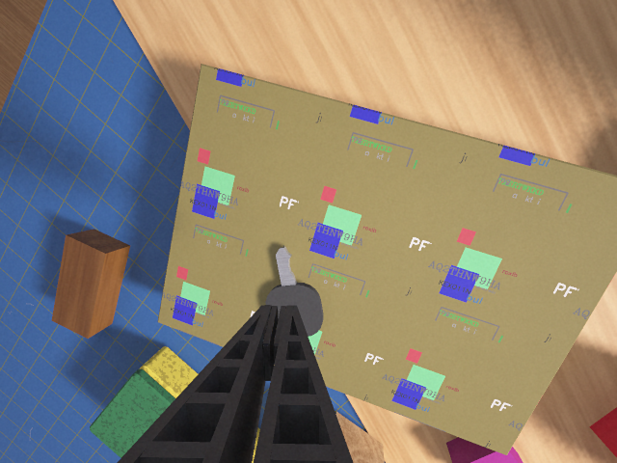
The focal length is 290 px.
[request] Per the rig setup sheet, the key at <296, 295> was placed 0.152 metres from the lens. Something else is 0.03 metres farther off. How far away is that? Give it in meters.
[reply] 0.182
